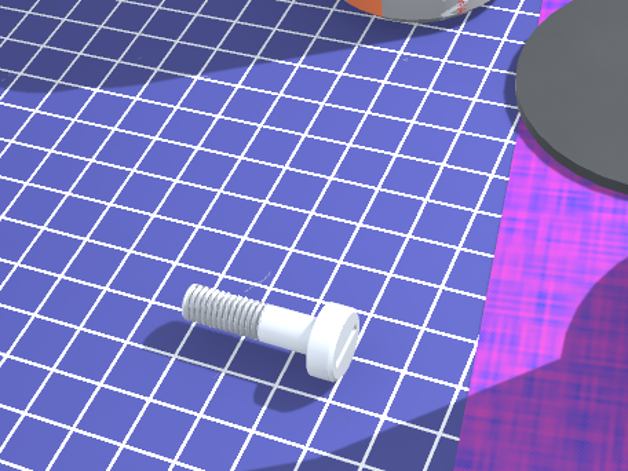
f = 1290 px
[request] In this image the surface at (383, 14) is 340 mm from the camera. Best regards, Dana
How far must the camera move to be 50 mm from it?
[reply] 290 mm
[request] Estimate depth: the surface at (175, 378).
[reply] Approximately 274 mm
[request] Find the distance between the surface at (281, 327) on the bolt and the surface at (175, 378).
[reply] Approximately 27 mm
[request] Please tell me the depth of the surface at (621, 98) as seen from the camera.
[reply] Approximately 313 mm
